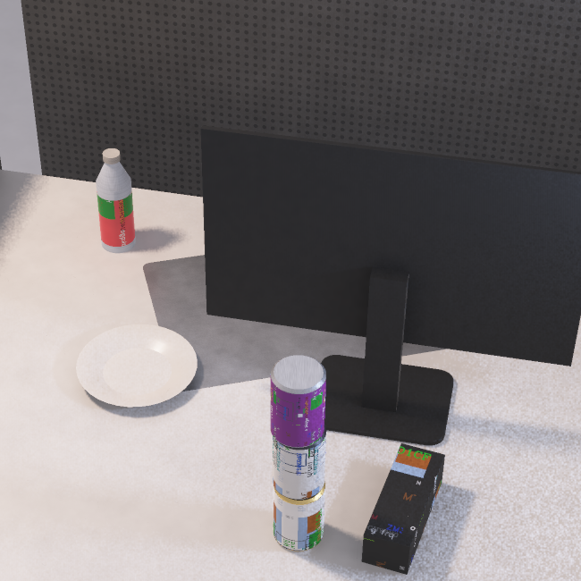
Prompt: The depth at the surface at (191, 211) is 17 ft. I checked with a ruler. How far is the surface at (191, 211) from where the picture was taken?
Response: 17 ft.

